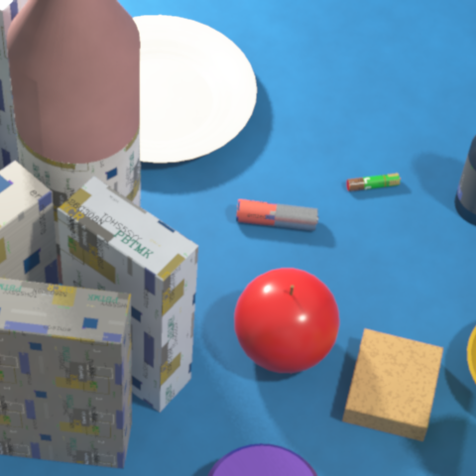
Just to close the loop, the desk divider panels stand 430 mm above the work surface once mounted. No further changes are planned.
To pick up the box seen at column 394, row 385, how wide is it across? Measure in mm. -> approx. 61 mm
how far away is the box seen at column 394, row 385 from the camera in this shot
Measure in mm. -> approx. 1069 mm
